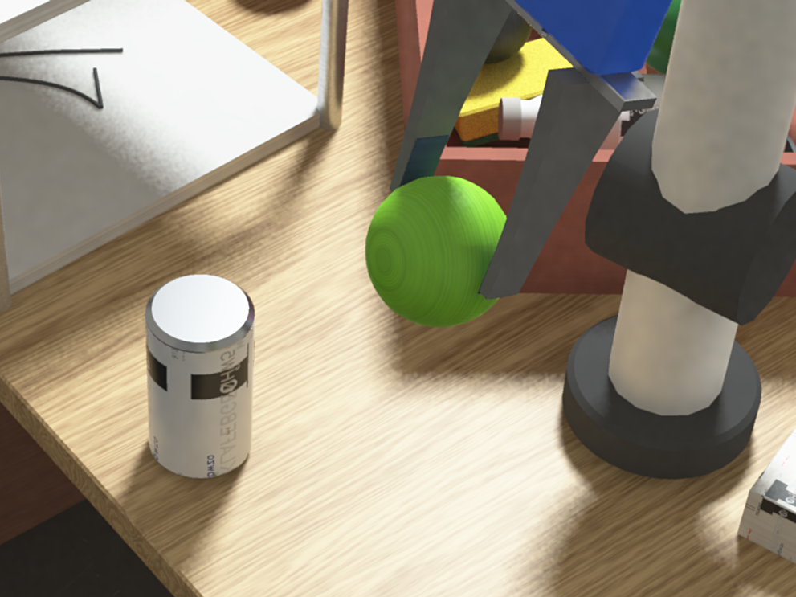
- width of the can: 0.06 m
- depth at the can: 1.24 m
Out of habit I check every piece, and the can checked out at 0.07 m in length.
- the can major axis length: 0.07 m
